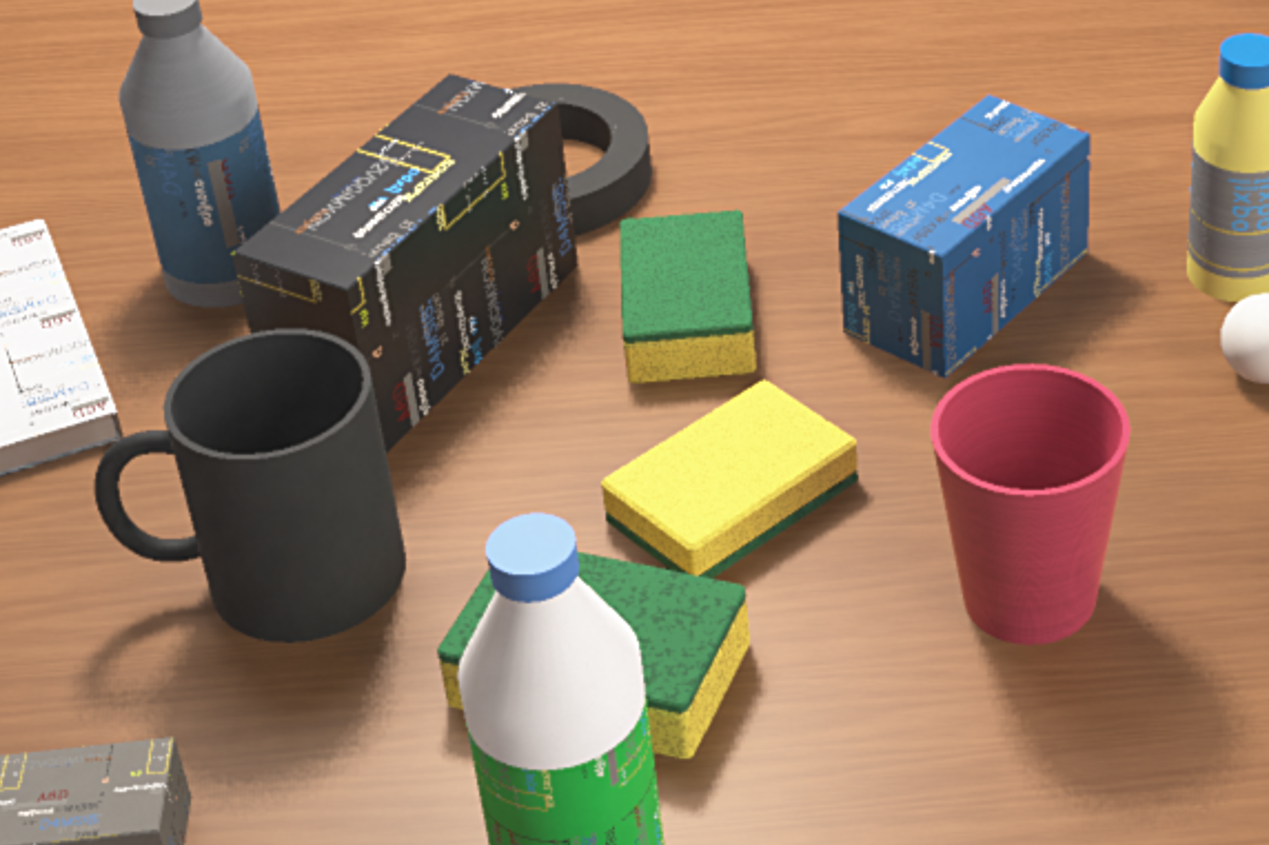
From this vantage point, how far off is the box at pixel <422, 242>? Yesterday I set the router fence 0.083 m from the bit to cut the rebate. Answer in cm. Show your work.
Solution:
Actual span ≈ 11.7 cm
Opposite edges: (347, 159), (509, 329)
Span in the image = √((509 - 347)² + (329 - 159)²) = 235 px
Focal length ≈ 2510 px
Depth = focal length · actual span / span in the image = 2510 · 11.7 / 235 = 125.0 cm
